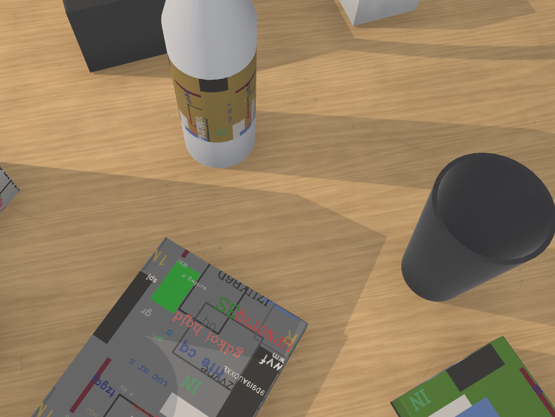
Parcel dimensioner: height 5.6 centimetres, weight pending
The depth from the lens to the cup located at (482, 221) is 38 centimetres.
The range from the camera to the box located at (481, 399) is 36 centimetres.
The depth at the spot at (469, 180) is 35 centimetres.
